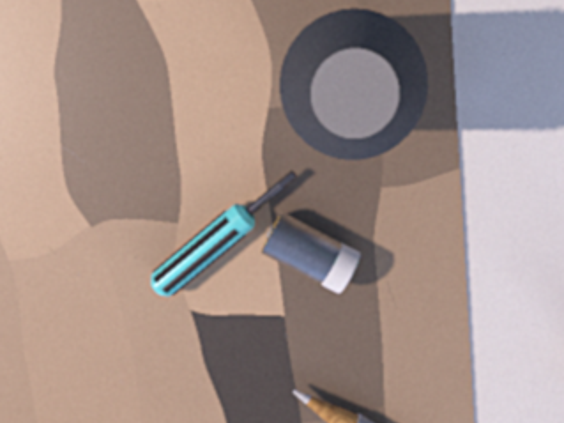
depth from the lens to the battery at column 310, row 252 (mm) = 379
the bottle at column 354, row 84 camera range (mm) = 236
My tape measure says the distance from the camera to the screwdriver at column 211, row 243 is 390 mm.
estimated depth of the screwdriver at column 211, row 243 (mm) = 390
